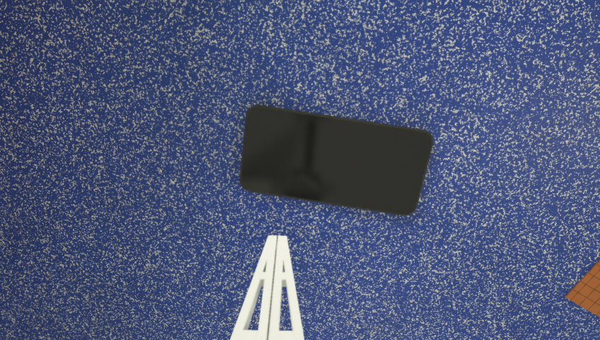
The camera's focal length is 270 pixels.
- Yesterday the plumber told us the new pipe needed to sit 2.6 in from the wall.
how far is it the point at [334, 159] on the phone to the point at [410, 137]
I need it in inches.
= 2.3
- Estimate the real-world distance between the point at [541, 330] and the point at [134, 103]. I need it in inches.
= 15.7
